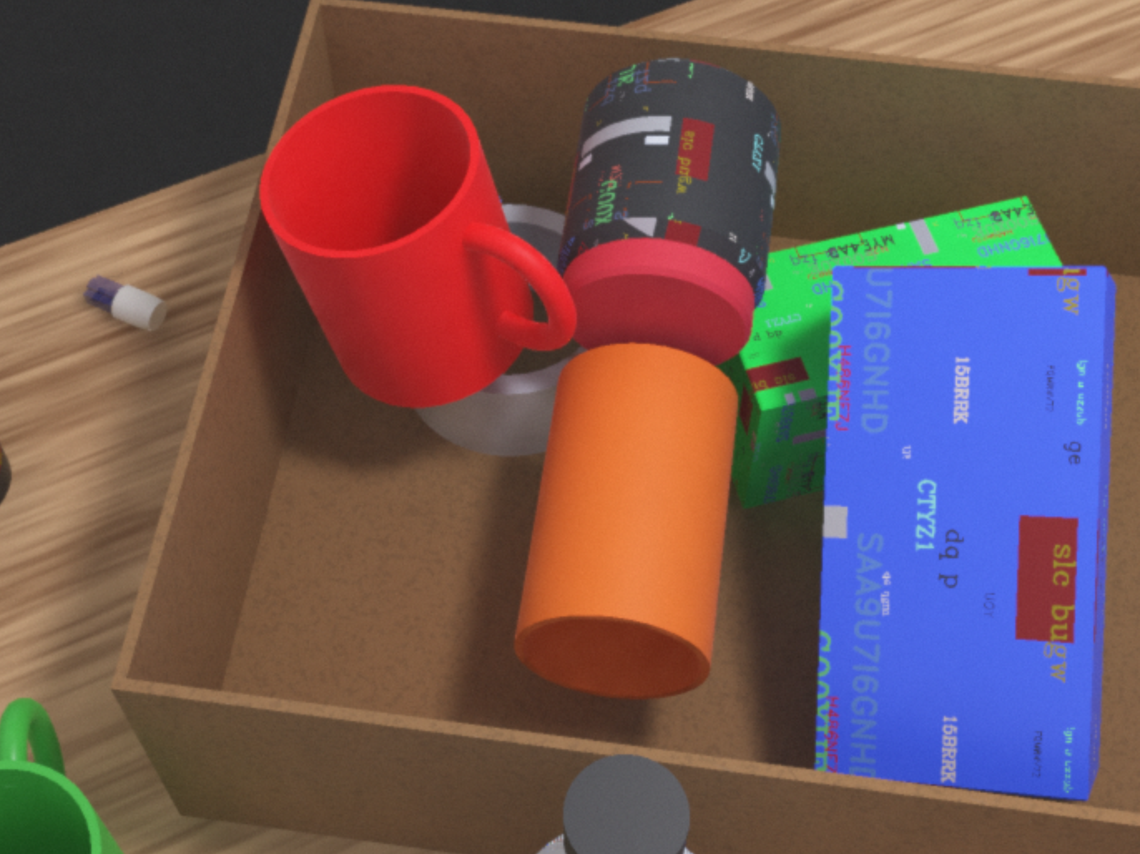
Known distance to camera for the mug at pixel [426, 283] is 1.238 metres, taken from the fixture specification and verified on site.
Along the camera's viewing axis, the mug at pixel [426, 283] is 1.238 metres out.
